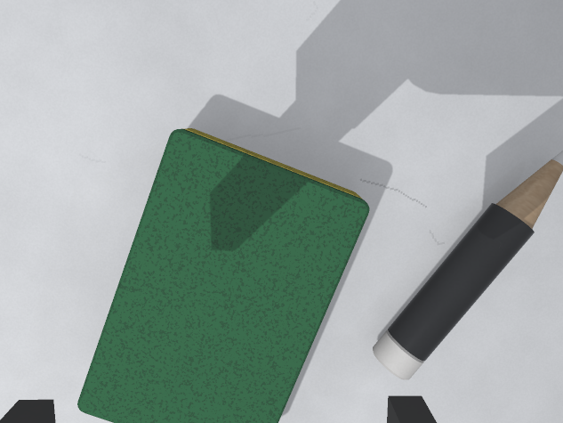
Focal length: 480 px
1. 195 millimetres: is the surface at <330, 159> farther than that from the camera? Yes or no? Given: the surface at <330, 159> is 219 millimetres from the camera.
Yes.
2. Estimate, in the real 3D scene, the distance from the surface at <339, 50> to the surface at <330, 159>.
About 48 millimetres.
